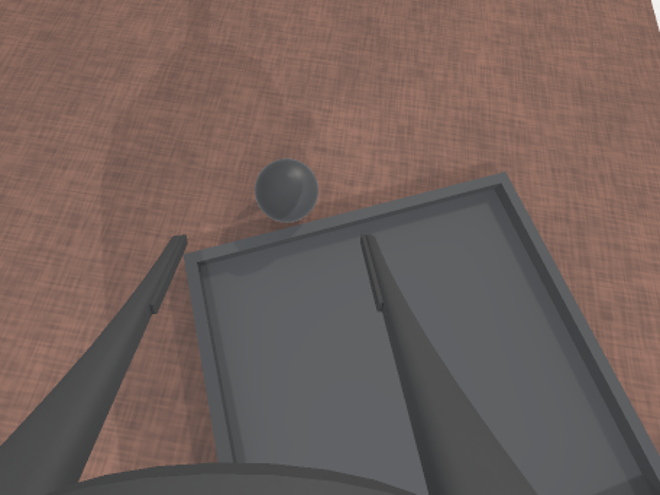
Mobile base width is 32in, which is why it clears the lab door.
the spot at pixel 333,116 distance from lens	11.3in
